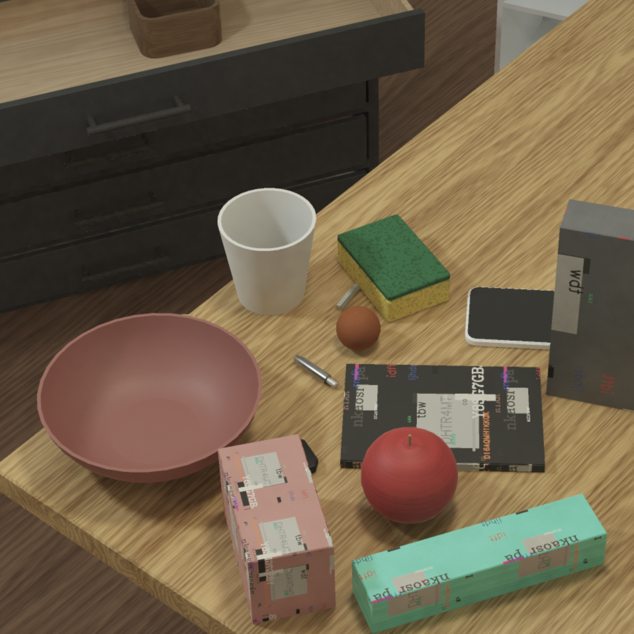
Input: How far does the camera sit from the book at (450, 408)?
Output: I'd say 1.54m.
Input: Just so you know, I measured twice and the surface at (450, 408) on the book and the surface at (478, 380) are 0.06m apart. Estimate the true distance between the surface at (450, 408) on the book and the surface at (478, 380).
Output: 0.06m
